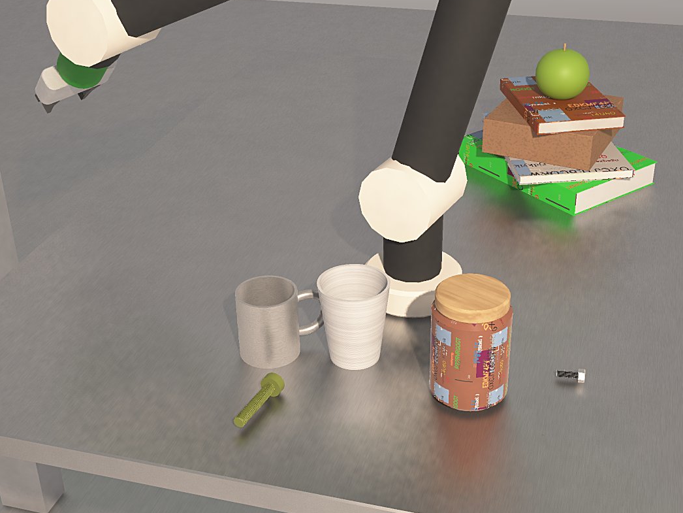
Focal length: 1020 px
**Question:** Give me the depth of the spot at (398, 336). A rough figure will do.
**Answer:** around 114 cm

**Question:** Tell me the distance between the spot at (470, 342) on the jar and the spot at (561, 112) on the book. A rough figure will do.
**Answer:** around 55 cm

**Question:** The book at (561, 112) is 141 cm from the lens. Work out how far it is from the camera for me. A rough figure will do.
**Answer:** 141 cm

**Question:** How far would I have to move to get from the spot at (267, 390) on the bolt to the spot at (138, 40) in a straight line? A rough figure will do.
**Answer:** around 43 cm

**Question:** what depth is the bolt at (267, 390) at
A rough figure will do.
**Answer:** around 103 cm

